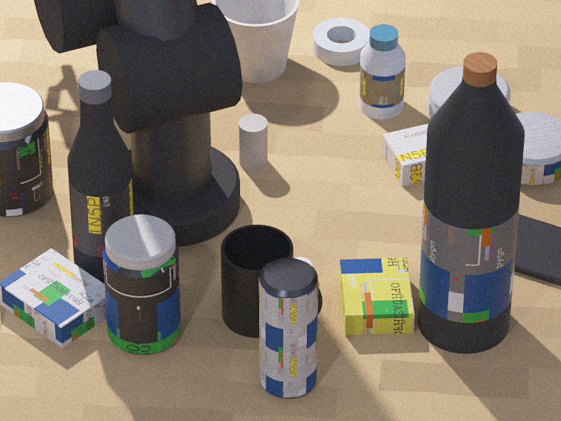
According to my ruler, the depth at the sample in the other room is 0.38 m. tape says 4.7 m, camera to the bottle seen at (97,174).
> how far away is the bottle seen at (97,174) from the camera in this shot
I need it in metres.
4.7
